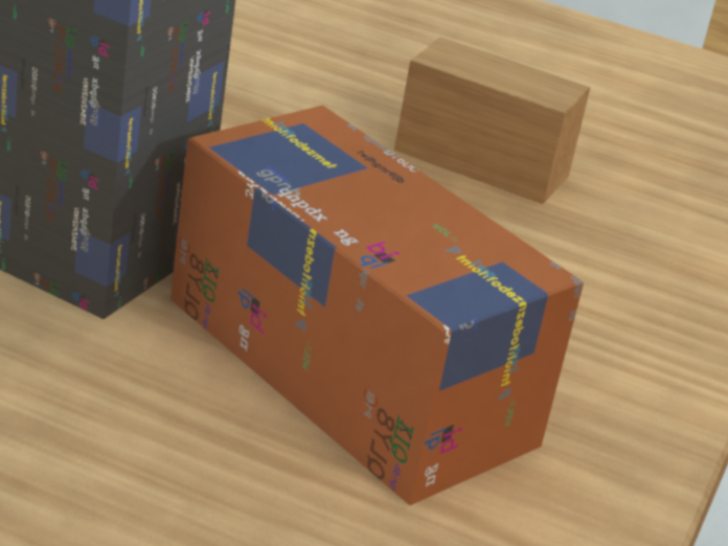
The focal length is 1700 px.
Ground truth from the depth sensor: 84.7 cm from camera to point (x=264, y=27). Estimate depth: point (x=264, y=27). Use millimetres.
847
